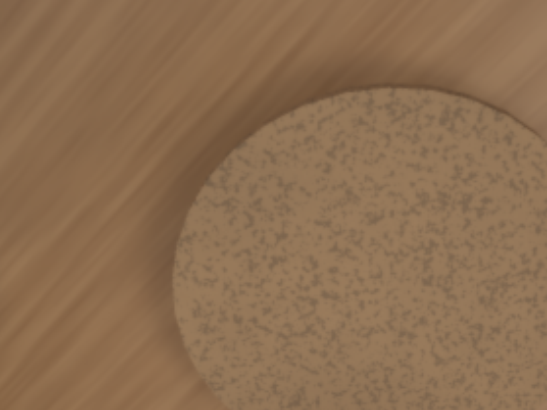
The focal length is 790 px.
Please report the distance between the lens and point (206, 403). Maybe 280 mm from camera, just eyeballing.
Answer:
about 207 mm
